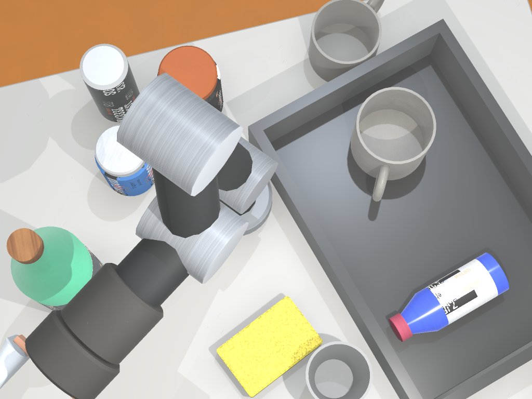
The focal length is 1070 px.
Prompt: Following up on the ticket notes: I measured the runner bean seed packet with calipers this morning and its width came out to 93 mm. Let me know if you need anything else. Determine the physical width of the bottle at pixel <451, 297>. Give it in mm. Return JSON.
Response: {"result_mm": 48}

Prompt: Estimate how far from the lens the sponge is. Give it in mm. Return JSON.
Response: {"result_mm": 1202}

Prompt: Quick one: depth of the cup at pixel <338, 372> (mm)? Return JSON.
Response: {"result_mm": 1219}

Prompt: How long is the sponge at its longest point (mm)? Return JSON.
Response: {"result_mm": 102}

